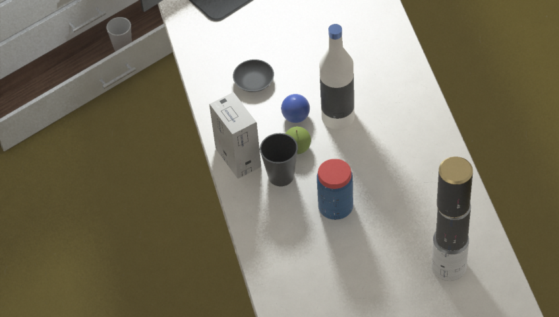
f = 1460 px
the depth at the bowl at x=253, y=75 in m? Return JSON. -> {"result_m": 3.44}
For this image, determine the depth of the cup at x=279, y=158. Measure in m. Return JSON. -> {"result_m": 3.26}
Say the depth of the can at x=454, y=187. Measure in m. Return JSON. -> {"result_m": 2.81}
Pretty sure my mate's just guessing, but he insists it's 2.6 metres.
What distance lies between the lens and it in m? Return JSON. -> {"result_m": 2.81}
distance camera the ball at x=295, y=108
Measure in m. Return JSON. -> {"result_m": 3.3}
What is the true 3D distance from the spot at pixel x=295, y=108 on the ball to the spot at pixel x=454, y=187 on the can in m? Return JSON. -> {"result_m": 0.6}
